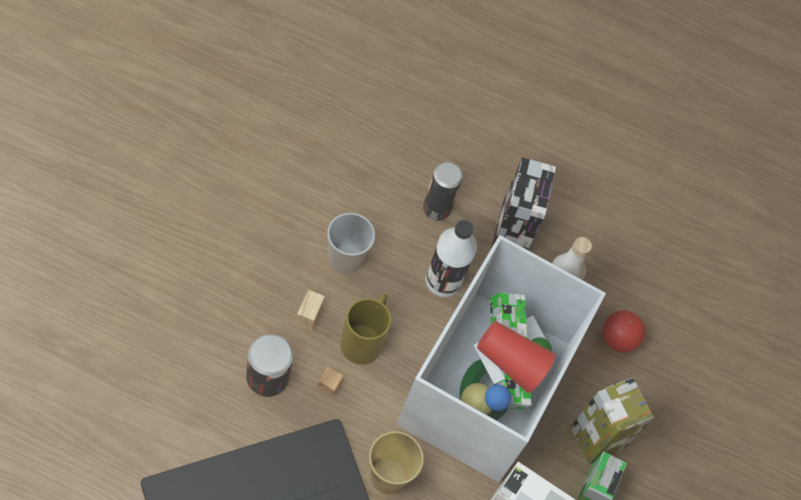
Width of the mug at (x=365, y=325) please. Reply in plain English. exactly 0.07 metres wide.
0.07 metres
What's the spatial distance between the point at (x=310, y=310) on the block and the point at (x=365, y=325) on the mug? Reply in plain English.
0.1 metres
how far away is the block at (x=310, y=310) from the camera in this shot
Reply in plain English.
It's 2.04 metres away.
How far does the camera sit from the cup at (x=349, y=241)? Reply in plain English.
It's 2.13 metres away.
